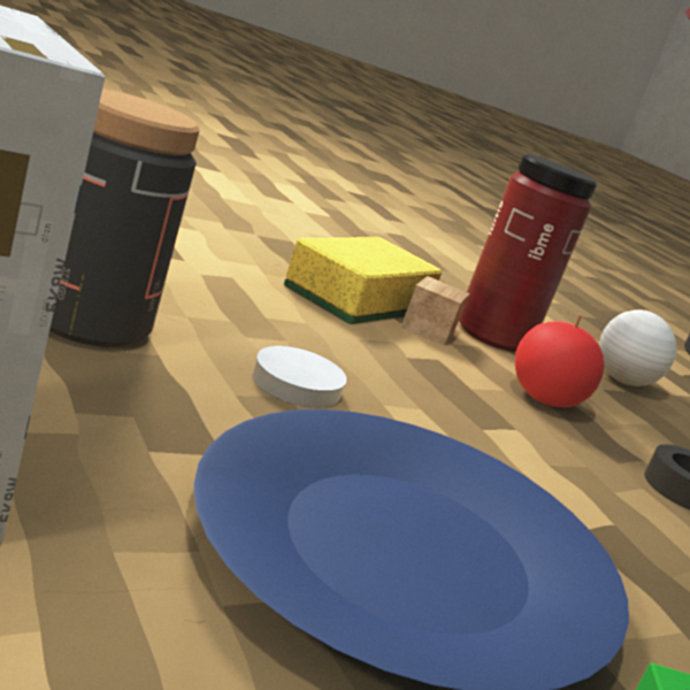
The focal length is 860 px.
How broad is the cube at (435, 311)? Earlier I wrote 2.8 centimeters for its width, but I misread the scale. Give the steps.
Depth ≈ 66.7 cm
Endpoints: (411, 301), (458, 320)
Size in pixels = √((458 − 411)² + (320 − 301)²) = 51 px
Physical size = depth × size in pixels ÷ focal length = 66.7 × 51 ÷ 860 = 4.0 cm
